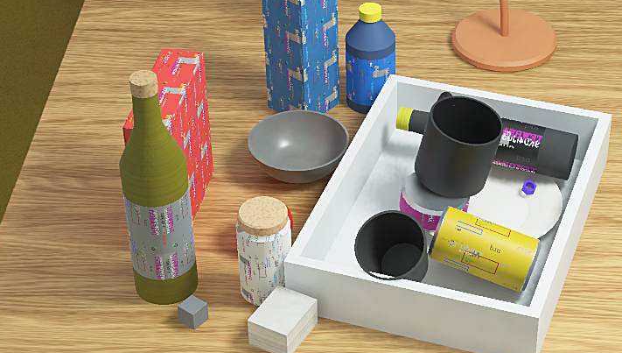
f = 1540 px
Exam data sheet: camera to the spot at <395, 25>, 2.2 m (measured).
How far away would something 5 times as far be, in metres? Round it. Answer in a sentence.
That comes to 11 m.
